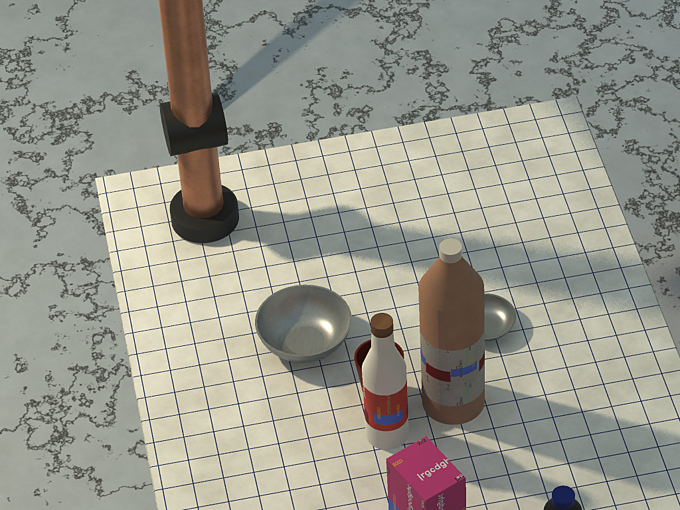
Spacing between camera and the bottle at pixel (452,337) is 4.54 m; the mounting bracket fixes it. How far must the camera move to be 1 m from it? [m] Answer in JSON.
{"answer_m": 3.54}
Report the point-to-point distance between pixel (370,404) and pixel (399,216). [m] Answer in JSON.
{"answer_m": 0.62}
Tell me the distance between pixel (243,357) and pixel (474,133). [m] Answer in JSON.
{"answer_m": 0.78}
